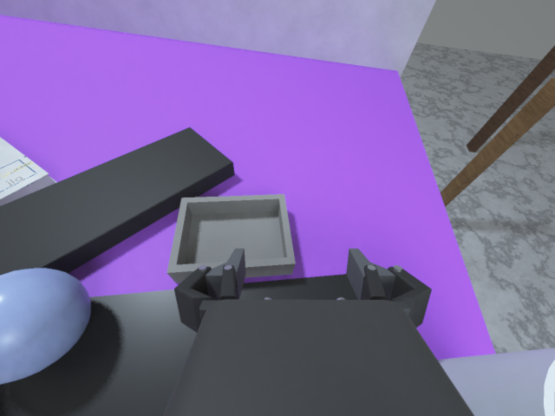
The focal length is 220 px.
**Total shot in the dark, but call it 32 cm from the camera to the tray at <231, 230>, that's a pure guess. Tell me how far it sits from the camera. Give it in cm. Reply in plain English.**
Looks like 23.5 cm.

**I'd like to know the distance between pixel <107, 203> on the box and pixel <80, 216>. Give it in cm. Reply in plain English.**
They're about 2.4 cm apart.

